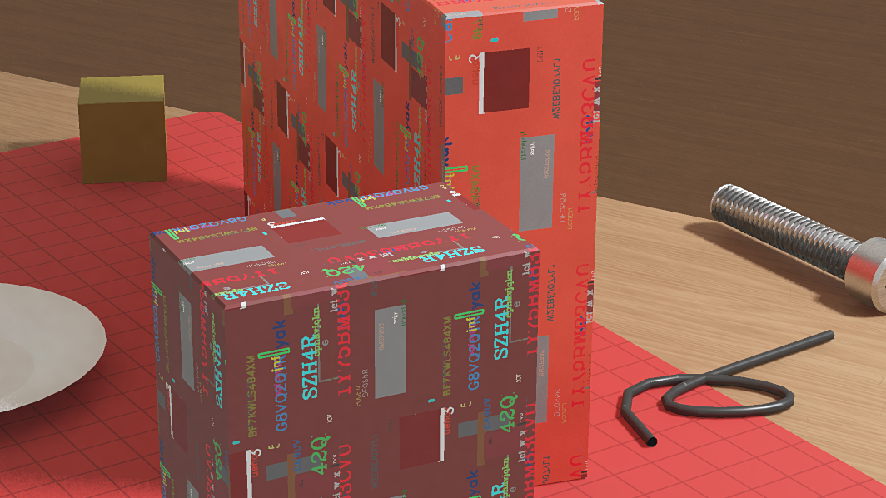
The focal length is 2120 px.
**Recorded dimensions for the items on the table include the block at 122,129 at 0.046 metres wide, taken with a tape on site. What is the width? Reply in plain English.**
From what you told me, 0.046 metres.

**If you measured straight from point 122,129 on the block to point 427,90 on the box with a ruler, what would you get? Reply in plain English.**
I get 0.39 metres.

